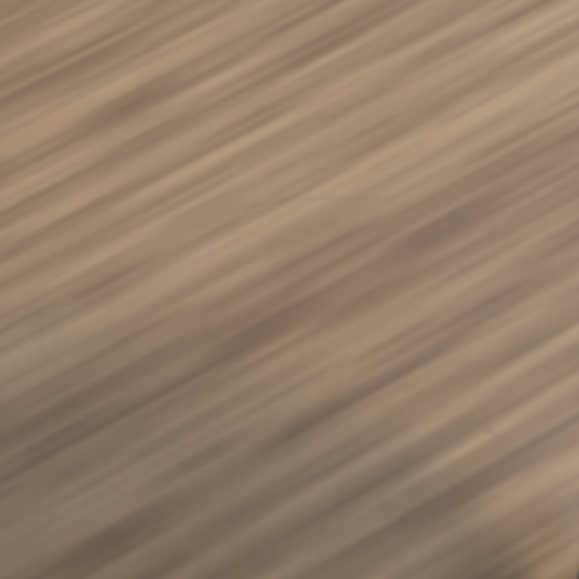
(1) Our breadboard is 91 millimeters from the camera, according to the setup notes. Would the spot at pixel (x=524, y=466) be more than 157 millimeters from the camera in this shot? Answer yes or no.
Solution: No
